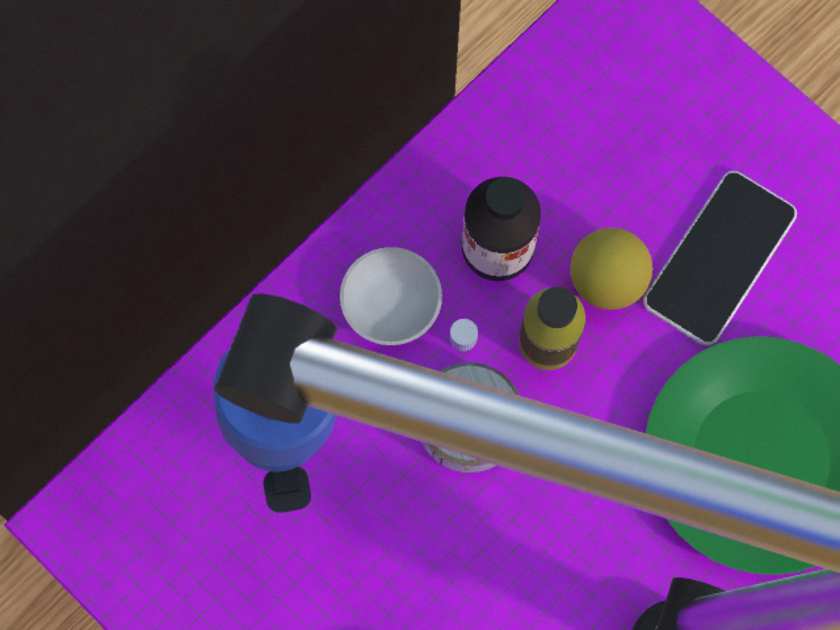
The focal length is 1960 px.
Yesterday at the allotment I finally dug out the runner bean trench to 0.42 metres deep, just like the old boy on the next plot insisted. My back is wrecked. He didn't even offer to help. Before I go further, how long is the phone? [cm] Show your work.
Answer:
Distance: about 162.2 cm
Endpoints: (675, 327), (764, 188)
Size in pixels = sqrt((764 - 675)^2 + (327 - 188)^2) = 165 px
Physical size = distance * size in pixels / focal length = 162.2 * 165 / 1960 = 13.7 cm
